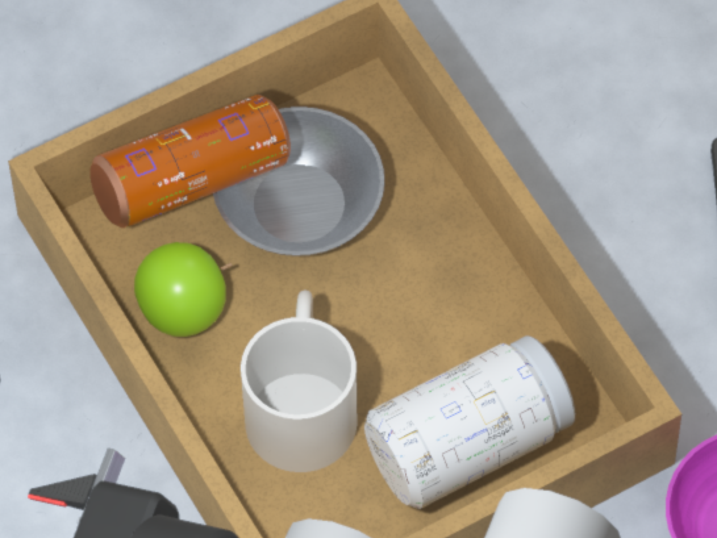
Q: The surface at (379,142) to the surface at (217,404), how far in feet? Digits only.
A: 0.8
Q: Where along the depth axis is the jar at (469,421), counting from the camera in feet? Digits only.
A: 8.3
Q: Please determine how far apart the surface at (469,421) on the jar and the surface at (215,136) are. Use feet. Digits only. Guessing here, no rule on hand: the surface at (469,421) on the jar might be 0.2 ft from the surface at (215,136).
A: 0.9
